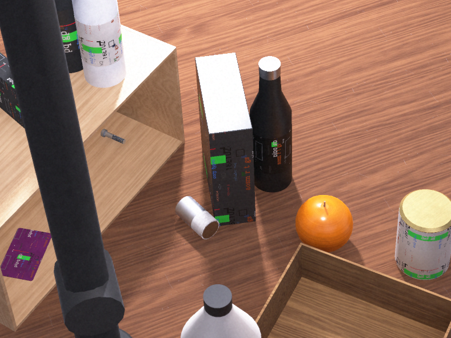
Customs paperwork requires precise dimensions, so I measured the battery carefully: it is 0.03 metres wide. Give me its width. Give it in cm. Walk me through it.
Real size = 3.0 cm (your figure)
There's nothing to calculate: the width is 3.0 cm.
